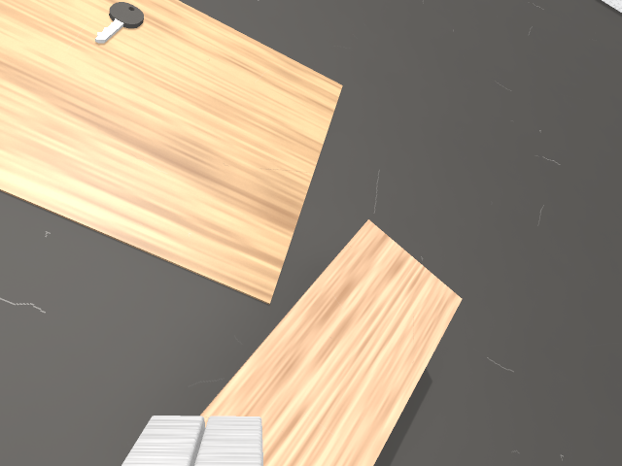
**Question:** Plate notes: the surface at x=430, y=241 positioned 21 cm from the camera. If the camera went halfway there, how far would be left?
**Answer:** 10.5 cm

